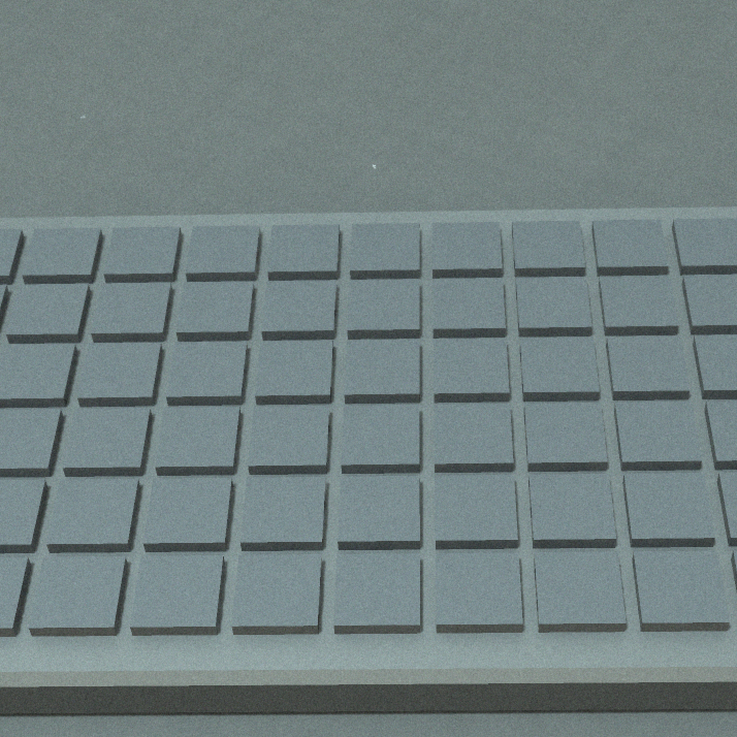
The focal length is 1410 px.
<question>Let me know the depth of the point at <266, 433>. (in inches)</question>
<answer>11.5</answer>
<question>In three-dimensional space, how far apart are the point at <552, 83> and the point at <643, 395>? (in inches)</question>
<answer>5.2</answer>
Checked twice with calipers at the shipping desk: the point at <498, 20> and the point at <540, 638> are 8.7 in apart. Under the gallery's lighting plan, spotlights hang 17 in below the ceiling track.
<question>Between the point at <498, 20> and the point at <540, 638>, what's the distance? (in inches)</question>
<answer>8.7</answer>
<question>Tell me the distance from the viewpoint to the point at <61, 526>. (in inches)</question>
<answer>11</answer>
